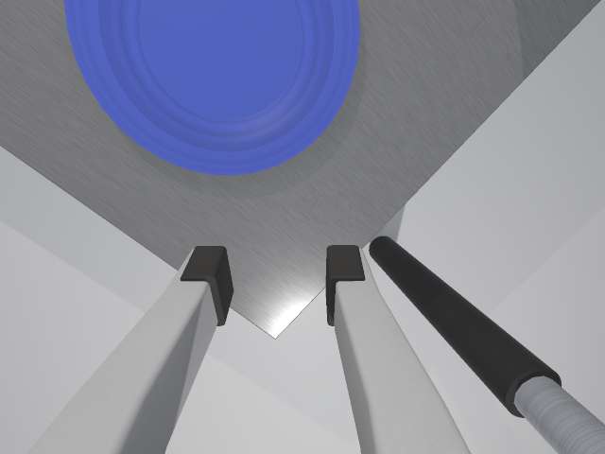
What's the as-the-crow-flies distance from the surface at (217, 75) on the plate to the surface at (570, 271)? 142.4 cm
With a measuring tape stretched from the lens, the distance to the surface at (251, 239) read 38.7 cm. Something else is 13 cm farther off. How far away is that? 51.7 cm
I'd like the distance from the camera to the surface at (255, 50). 32.9 cm
